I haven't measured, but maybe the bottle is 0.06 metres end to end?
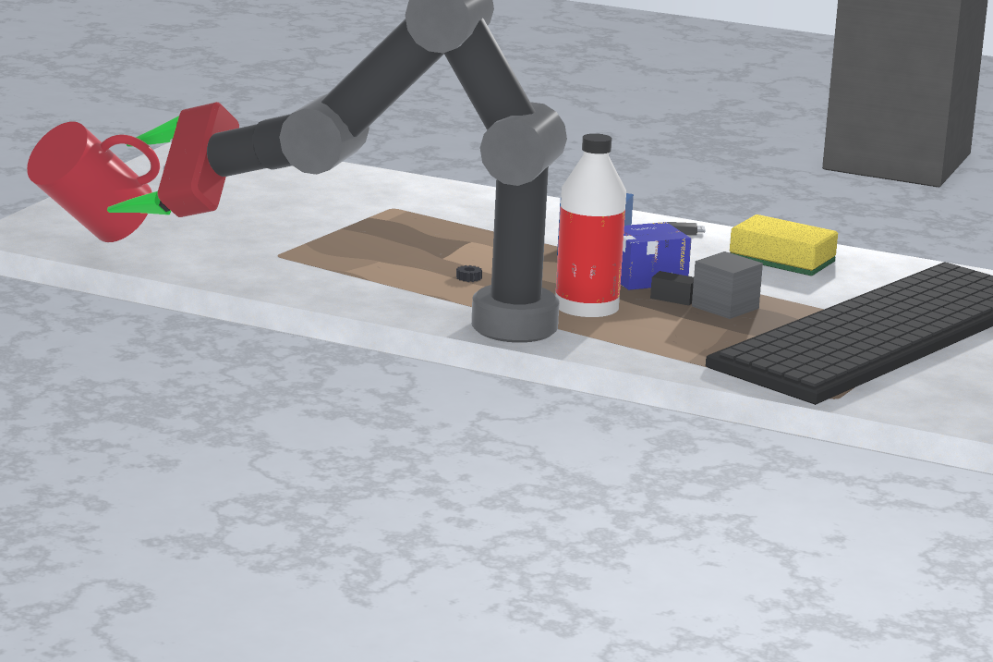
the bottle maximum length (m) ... 0.19
